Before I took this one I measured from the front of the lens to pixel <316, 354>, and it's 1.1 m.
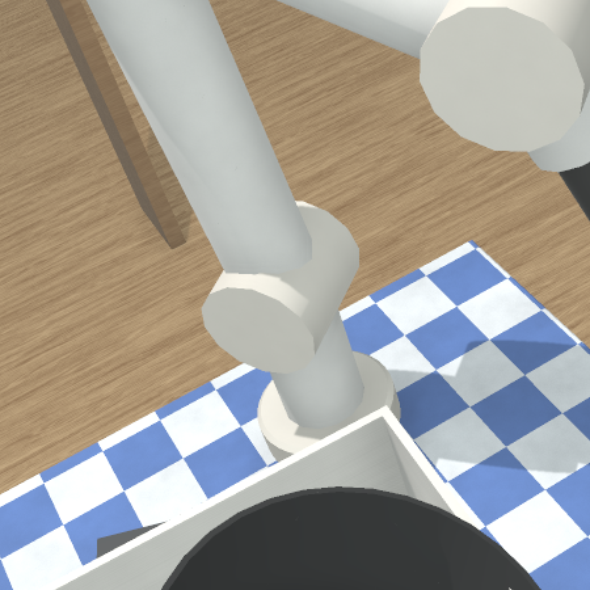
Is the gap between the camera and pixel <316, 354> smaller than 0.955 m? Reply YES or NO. NO.
